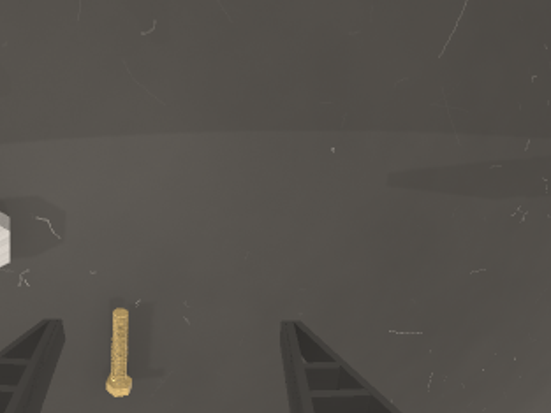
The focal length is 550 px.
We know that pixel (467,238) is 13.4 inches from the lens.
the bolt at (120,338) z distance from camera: 9.8 inches.
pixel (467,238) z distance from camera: 13.4 inches.
